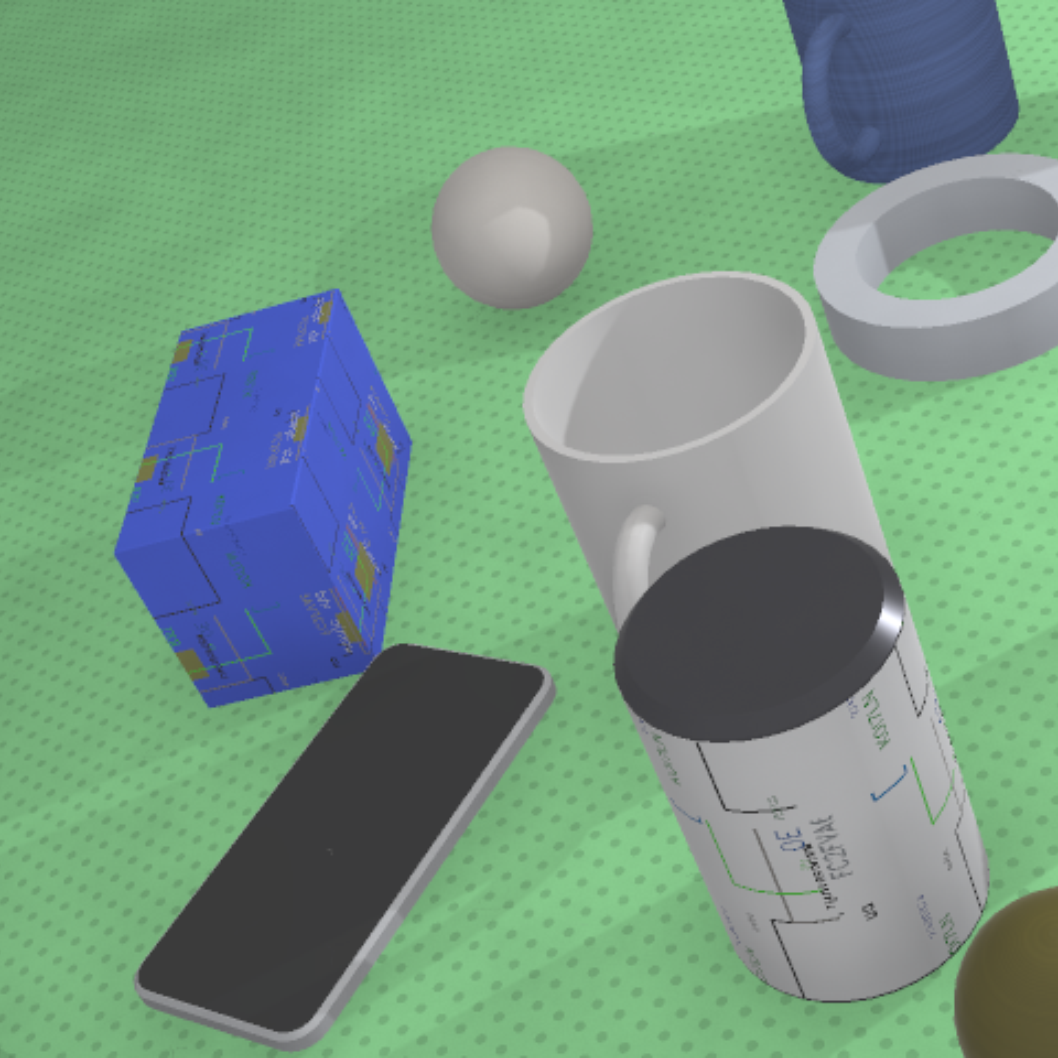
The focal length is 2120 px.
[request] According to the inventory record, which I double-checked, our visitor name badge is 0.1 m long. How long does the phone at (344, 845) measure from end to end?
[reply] Roughly 0.151 m at its longest.
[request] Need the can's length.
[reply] It comes to about 0.126 m.
